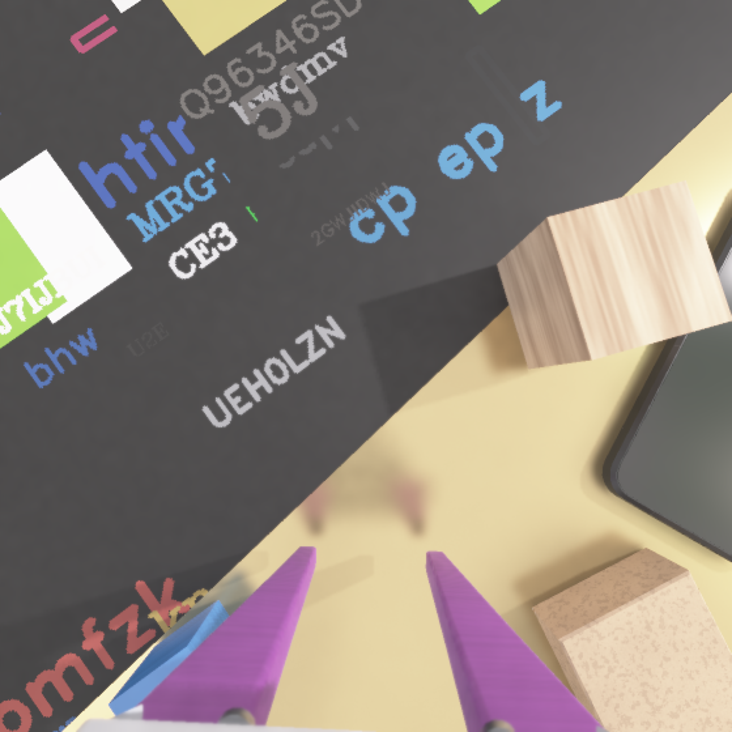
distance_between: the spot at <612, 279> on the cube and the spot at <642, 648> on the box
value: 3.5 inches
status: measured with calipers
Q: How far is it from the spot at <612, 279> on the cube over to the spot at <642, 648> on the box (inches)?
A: 3.5
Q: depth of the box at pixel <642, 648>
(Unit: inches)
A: 3.9
